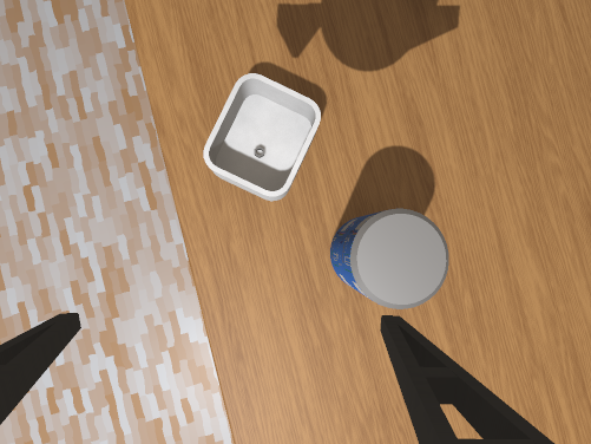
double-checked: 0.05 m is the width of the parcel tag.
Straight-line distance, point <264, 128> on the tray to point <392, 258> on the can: 0.19 m.
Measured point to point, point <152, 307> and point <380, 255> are 0.92 m apart.
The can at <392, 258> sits 0.27 m from the camera.
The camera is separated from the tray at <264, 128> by 0.38 m.
